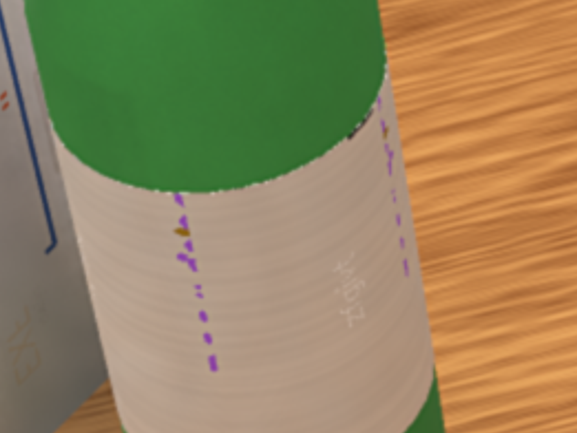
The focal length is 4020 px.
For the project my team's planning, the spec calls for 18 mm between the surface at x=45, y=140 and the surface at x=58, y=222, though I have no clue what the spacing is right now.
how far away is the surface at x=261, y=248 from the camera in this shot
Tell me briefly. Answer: Roughly 689 mm.
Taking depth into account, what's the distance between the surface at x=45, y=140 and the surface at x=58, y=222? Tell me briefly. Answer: 20 mm
